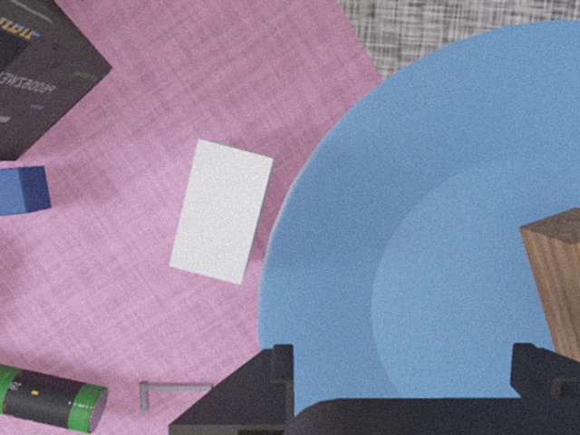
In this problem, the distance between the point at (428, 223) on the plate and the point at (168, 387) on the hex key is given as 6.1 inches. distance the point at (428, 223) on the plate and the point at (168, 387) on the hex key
6.1 inches
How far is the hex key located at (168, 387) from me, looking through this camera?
about 9 inches
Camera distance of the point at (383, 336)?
about 8.8 inches
